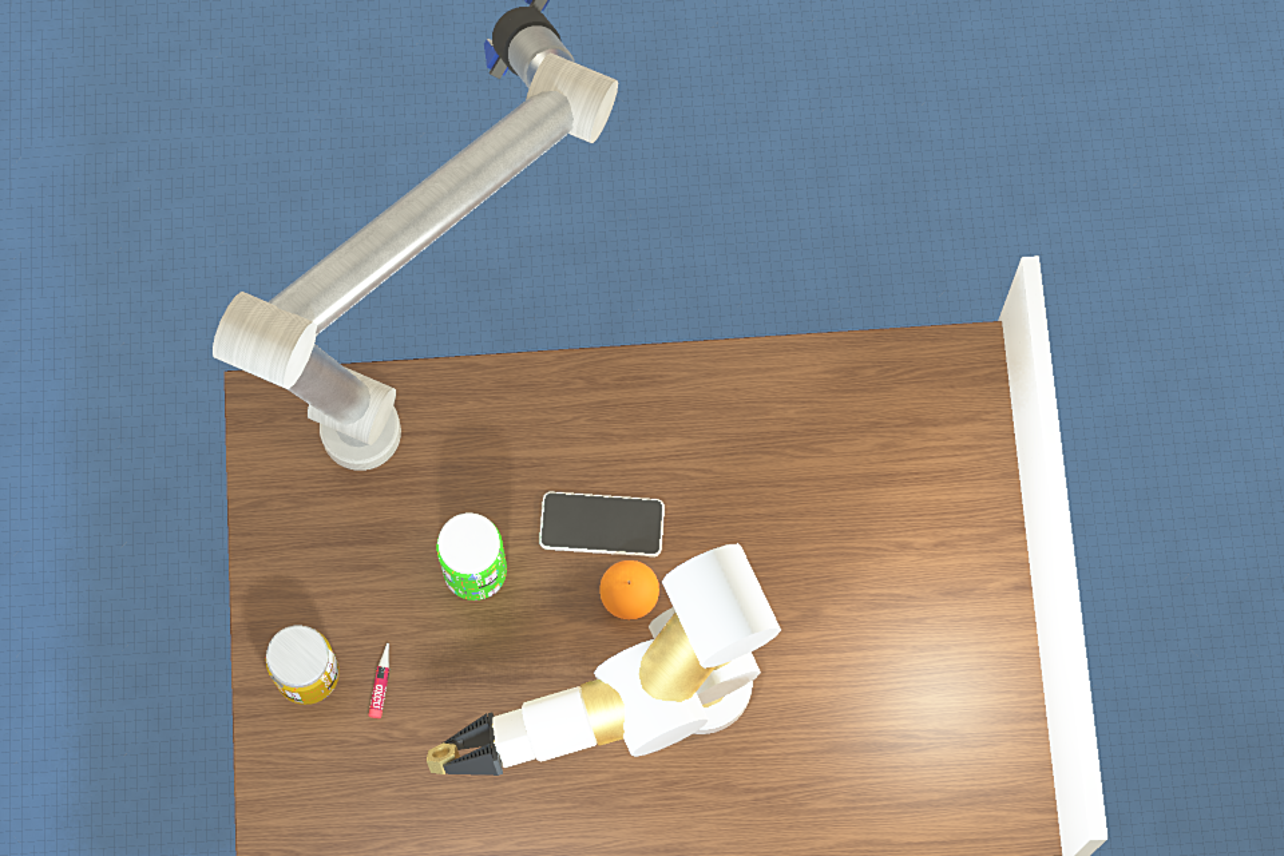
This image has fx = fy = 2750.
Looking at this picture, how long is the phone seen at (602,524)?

Approx. 0.15 m

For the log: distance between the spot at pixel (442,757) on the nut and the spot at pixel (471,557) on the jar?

Approx. 0.27 m

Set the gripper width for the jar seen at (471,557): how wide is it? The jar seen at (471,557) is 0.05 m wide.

0.05 m

